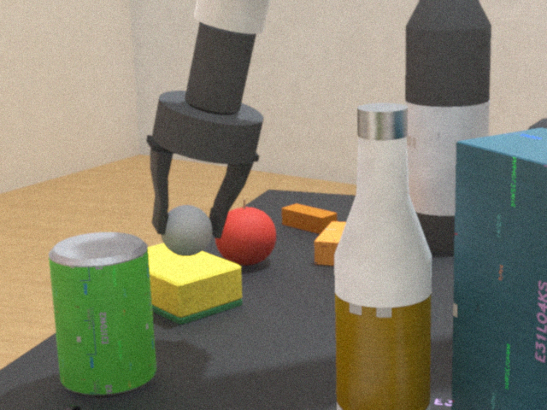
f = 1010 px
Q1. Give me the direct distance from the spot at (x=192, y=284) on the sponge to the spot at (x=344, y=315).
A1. roughly 294 mm

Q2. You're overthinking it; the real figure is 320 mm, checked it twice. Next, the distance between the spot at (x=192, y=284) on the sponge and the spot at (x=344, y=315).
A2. 320 mm

